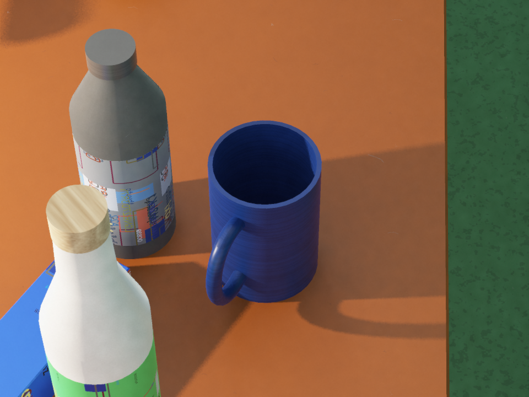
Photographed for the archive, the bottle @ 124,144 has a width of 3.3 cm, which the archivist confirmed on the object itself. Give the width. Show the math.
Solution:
Physical size = 3.3 cm (as stated)
No estimate is needed, so the answer is 3.3 cm.
